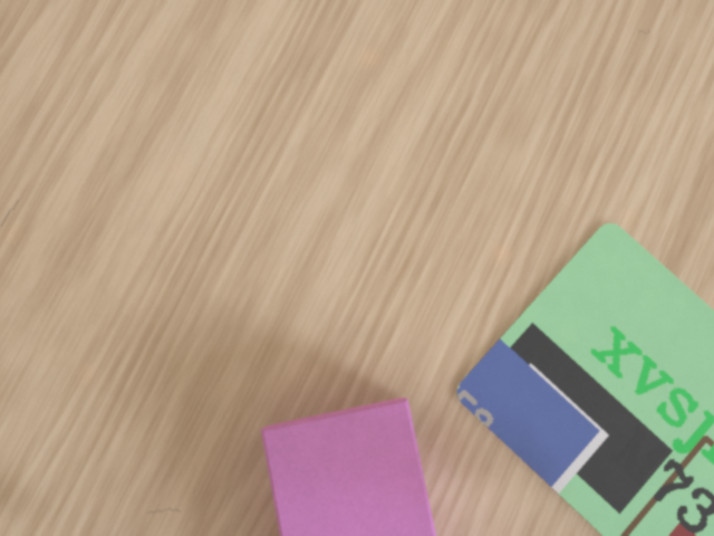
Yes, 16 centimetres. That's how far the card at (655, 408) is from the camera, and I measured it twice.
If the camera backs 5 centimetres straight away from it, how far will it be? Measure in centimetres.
21 centimetres.
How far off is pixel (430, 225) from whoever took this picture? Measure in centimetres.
16.6 centimetres.
